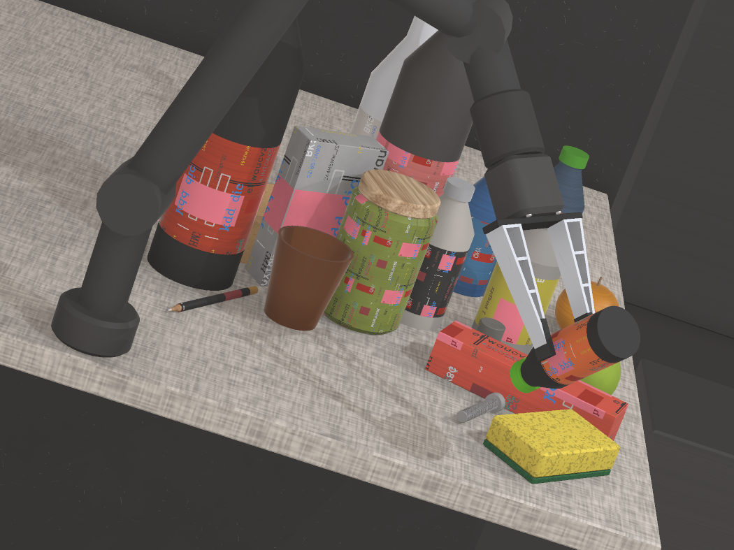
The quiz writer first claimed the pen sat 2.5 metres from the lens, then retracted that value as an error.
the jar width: 0.09 metres
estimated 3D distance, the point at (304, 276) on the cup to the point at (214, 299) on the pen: 0.09 metres
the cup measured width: 0.07 metres
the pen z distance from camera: 2.26 metres
